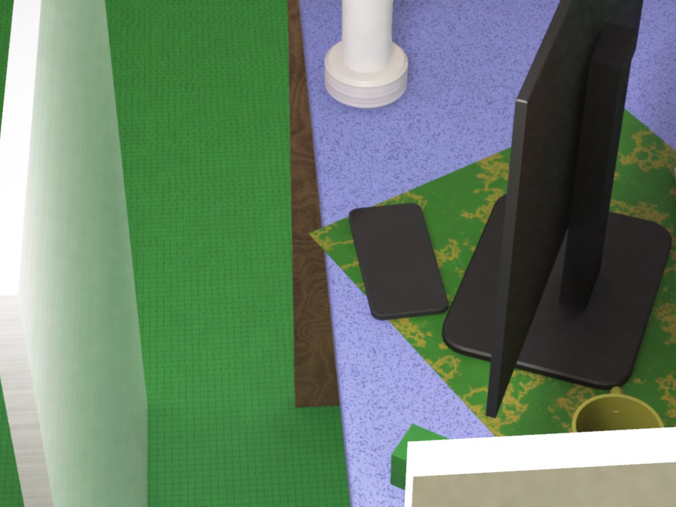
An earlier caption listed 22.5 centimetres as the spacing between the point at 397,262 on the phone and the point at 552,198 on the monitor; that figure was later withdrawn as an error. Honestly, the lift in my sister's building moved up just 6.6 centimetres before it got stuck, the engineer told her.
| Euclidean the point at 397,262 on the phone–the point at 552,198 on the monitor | 26.9 centimetres |
